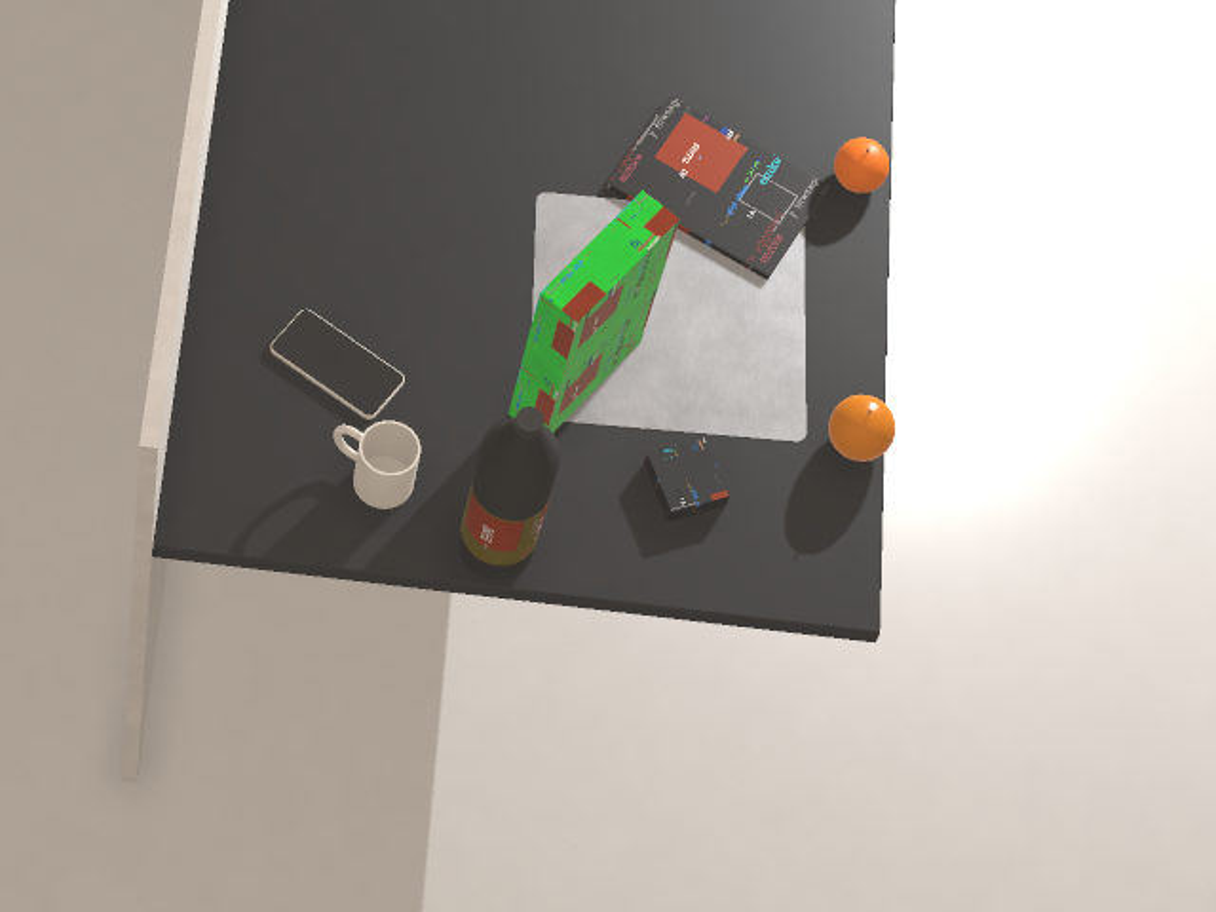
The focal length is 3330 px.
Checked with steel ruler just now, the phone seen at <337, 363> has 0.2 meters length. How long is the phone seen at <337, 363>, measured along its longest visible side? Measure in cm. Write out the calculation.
True size ~ 20.0 cm, as given
So the length is 20.0 cm.
